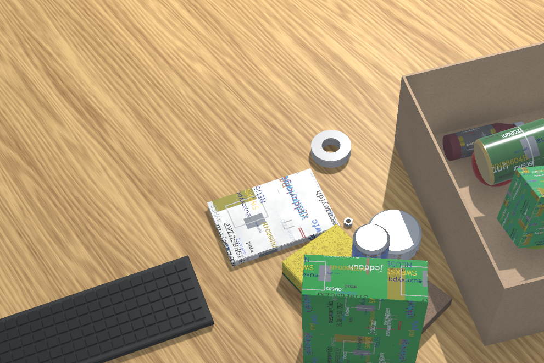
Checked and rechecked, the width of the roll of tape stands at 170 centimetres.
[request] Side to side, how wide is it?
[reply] That 170 centimetres doesn't fit this picture. I'd estimate 6.7 centimetres.
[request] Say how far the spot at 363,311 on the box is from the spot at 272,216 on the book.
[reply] 33.6 centimetres
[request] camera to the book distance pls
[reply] 147.5 centimetres
